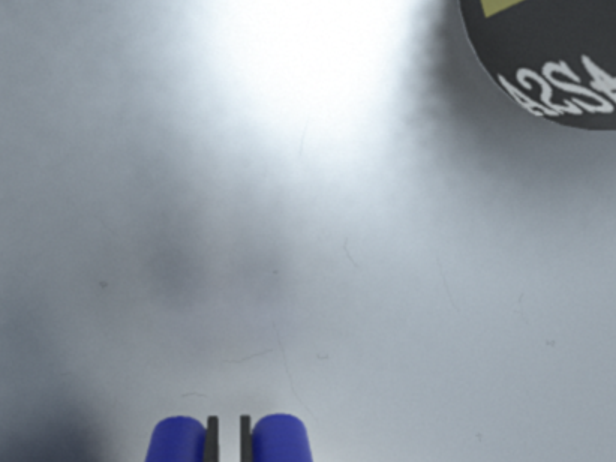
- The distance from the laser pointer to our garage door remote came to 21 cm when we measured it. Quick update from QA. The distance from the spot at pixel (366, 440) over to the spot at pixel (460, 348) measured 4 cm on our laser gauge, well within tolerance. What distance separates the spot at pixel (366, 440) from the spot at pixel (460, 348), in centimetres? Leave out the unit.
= 4
